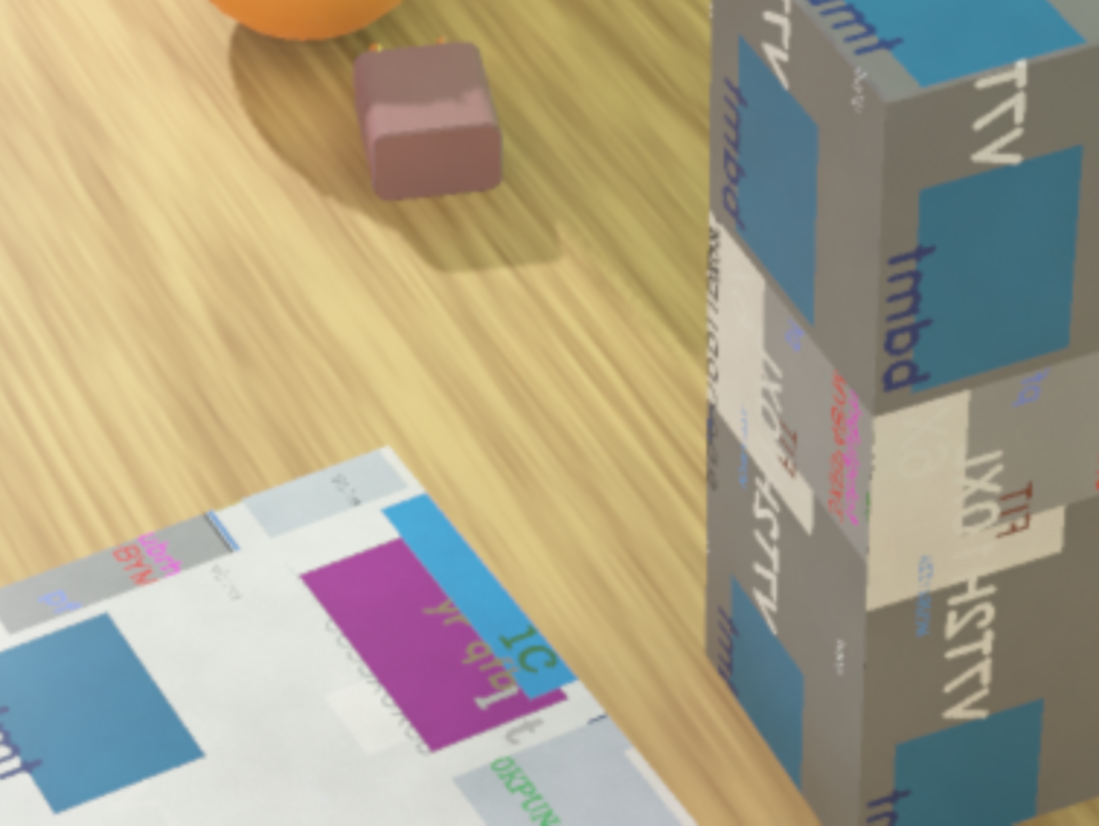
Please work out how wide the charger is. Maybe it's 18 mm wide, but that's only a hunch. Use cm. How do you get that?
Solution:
Depth ≈ 110.6 cm
Opposite edges: (360, 125), (496, 111)
Span in the image = √((496 - 360)² + (125 - 111)²) = 137 px
Focal length ≈ 4160 px
Real span = depth · span in the image / focal length = 110.6 · 137 / 4160 = 3.6 cm
